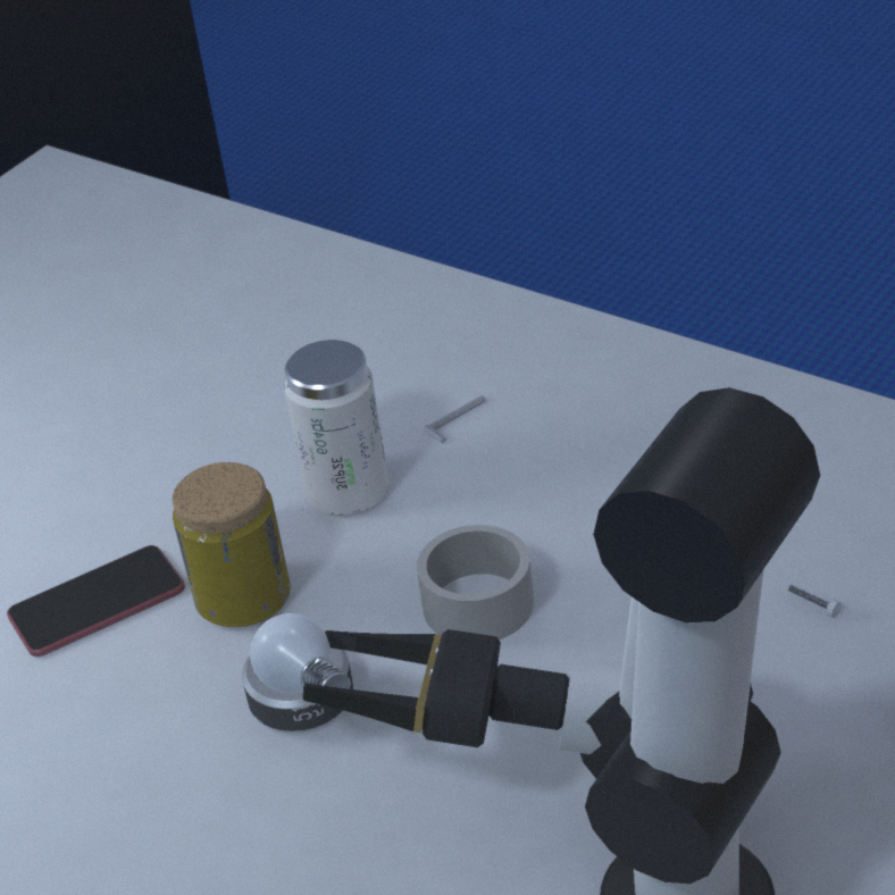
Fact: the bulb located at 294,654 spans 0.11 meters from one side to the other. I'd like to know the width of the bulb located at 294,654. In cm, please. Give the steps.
Actual span = 11.0 cm (from the question)
So the width is 11.0 cm.
